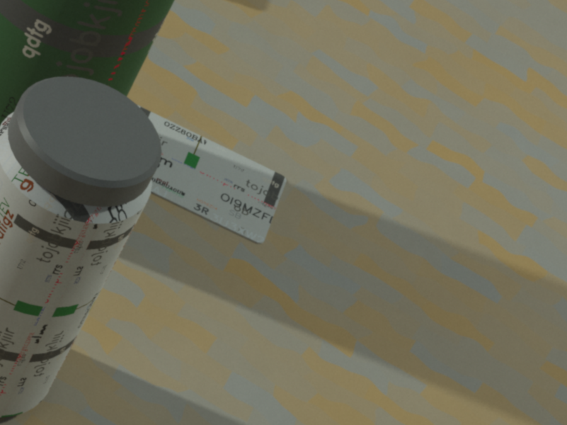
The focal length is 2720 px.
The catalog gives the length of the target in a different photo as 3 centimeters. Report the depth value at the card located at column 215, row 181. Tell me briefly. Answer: Maybe 131.9 centimeters.
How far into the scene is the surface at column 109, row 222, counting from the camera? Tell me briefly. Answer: 107.7 centimeters.
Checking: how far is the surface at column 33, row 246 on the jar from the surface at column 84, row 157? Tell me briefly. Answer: Looks like 4.3 centimeters.
